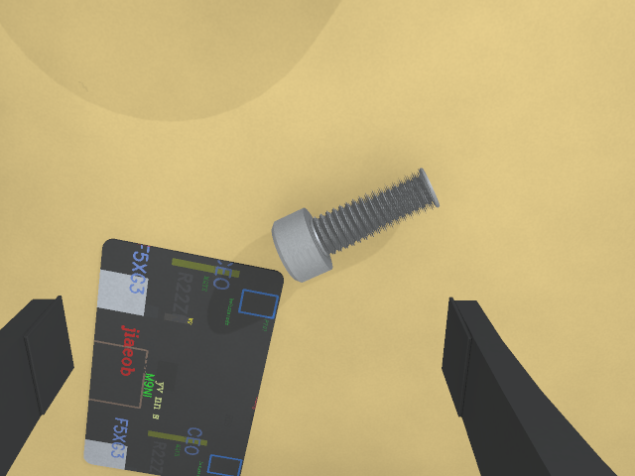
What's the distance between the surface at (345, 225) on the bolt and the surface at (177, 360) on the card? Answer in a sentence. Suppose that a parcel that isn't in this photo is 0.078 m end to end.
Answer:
The direct distance between the surface at (345, 225) on the bolt and the surface at (177, 360) on the card works out to 0.073 m.
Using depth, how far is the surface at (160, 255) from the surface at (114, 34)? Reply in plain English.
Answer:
Straight-line distance, the surface at (160, 255) to the surface at (114, 34): 0.062 m.
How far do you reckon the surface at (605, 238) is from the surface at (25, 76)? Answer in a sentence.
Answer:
The Euclidean distance from the surface at (605, 238) to the surface at (25, 76) measures 0.167 m.
